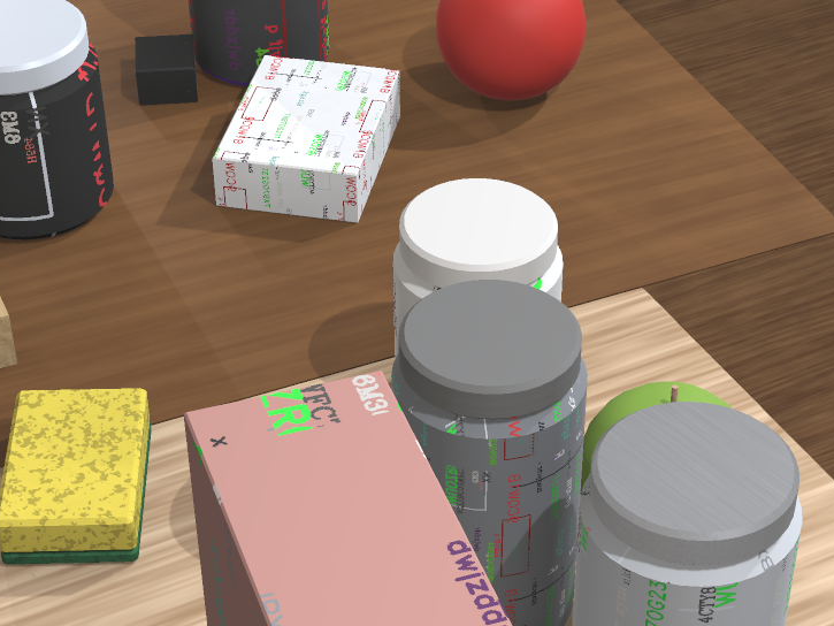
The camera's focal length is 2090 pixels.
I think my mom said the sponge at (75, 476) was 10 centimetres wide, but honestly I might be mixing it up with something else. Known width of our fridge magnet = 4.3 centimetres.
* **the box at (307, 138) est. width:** 8 centimetres
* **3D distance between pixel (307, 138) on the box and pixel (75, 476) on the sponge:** 26 centimetres
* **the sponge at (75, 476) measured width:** 6 centimetres
